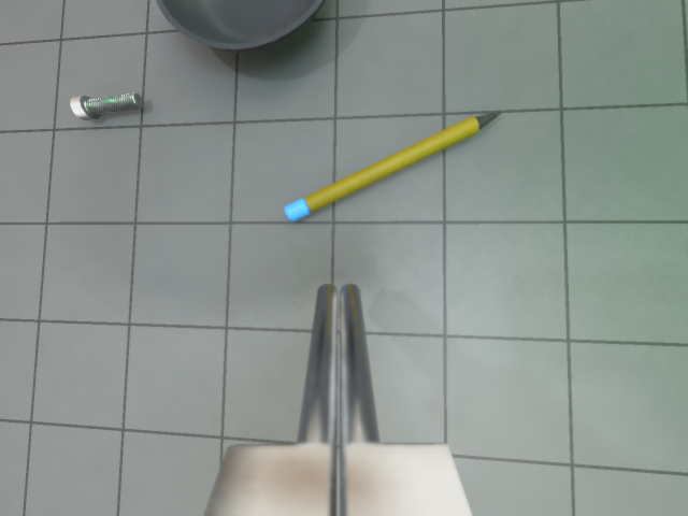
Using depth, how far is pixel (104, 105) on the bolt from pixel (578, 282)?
27.6 centimeters.
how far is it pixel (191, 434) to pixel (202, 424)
0.9 centimeters.
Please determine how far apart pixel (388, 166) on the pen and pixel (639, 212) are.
12.6 centimeters.
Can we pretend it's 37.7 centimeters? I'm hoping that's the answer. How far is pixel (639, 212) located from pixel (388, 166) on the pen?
12.6 centimeters.
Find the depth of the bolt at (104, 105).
16.3 centimeters.
